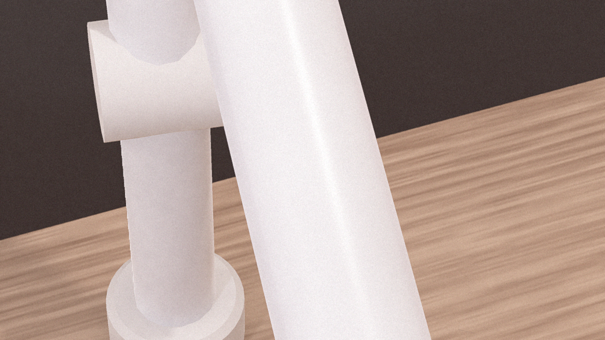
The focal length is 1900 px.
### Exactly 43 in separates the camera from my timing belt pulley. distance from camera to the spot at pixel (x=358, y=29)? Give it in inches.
59.2

